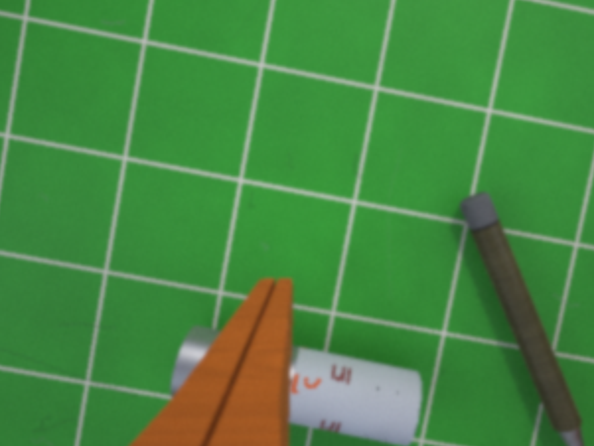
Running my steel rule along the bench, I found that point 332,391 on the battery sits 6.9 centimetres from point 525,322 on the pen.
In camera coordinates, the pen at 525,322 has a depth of 15.7 centimetres.
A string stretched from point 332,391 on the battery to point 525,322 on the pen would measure 6.9 centimetres.
